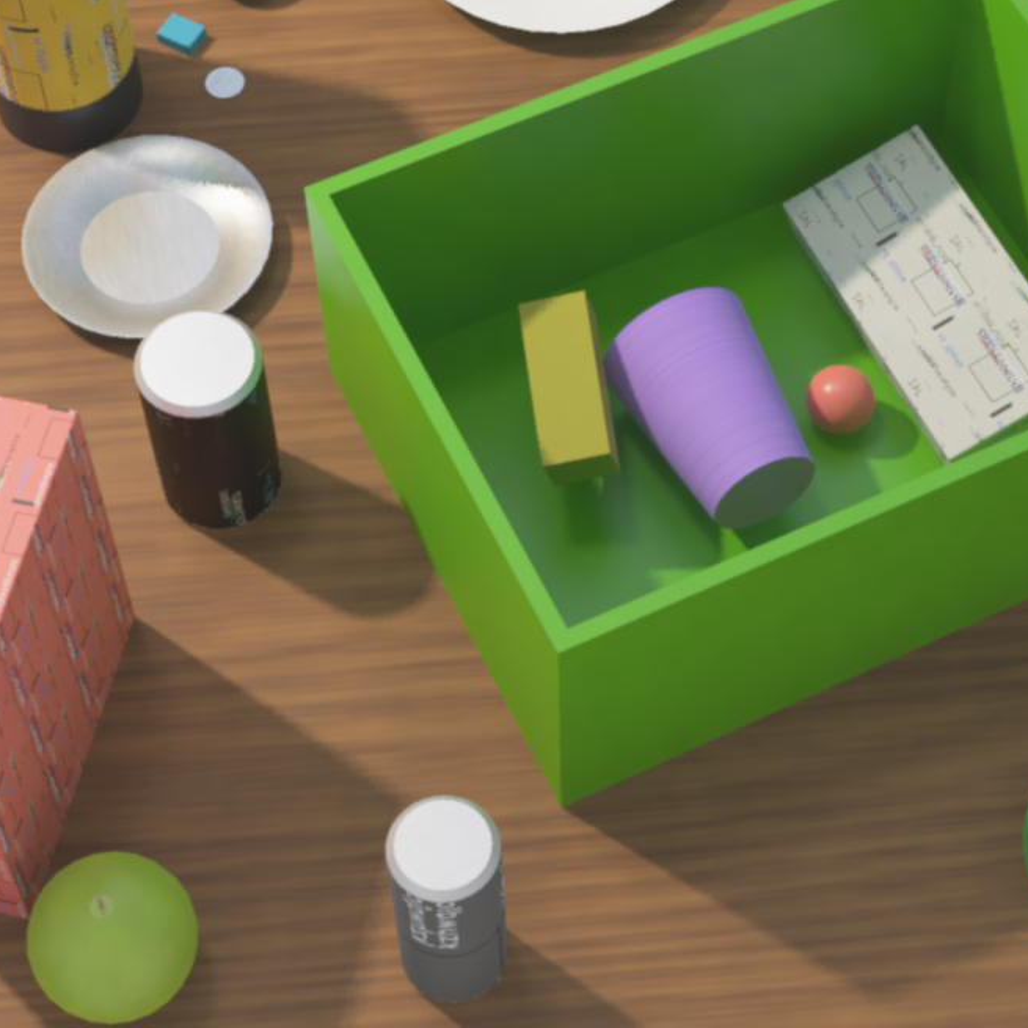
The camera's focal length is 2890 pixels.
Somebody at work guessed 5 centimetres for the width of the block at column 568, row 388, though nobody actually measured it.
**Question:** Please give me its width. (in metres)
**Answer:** 0.04 meters

